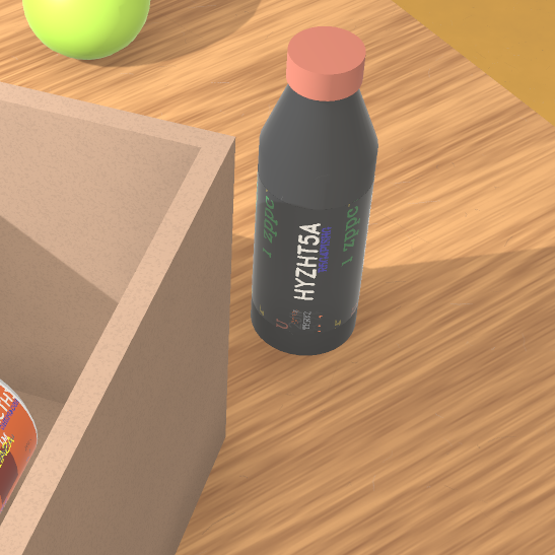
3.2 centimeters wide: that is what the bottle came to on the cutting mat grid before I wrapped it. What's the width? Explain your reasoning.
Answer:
Actual size: about 3.2 cm, as given
Answer: 3.2 cm
